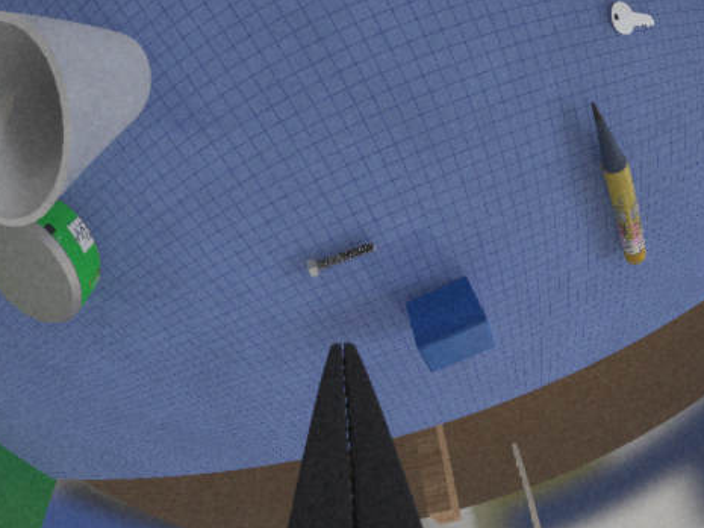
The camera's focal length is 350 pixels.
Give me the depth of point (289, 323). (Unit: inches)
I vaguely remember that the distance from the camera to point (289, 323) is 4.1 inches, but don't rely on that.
~8.9 inches
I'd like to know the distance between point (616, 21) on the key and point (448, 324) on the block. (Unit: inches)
~7.8 inches
